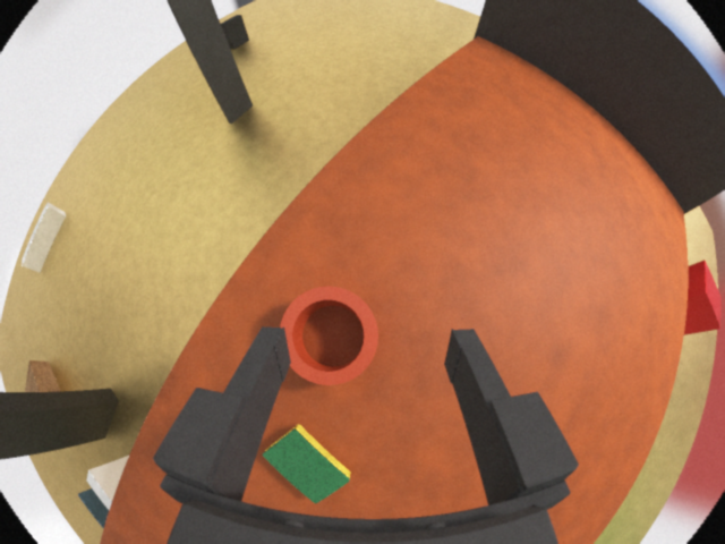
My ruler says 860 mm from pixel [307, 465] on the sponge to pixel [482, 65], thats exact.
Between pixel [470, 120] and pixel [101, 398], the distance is 2230 mm.
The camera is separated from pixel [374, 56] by 1800 mm.
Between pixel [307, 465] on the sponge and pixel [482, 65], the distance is 860 mm.
